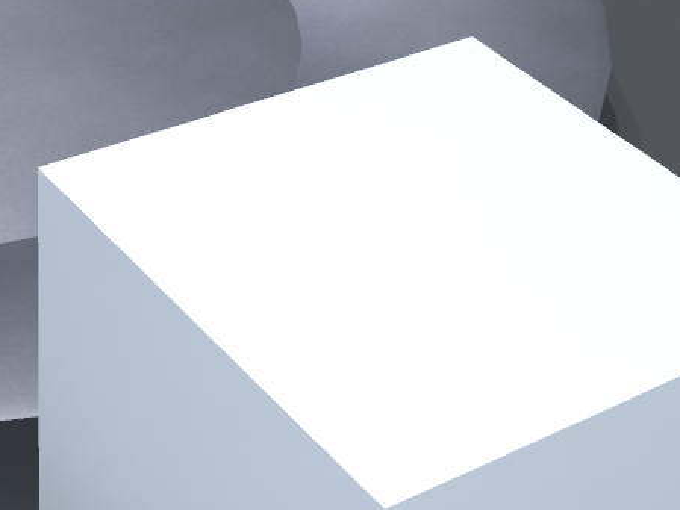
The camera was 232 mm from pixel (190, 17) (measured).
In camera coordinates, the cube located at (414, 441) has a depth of 113 mm.
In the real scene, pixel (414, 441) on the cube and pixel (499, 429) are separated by 6 mm, point to point.
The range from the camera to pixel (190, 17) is 232 mm.
